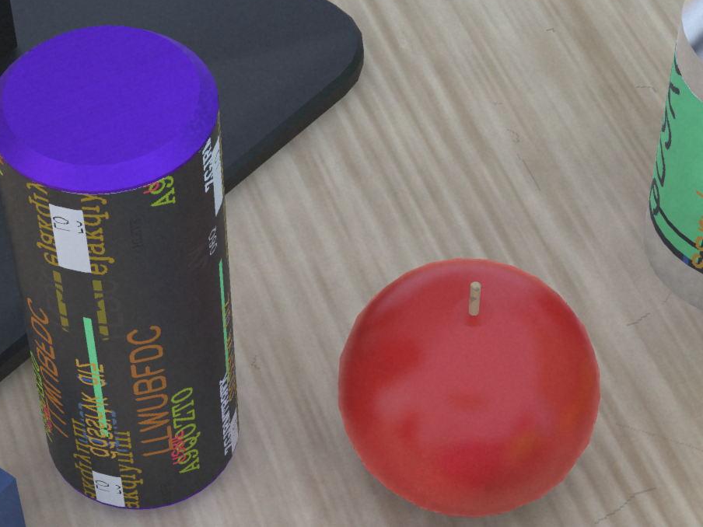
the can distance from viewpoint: 450 millimeters.
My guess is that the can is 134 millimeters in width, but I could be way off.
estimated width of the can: 51 millimeters.
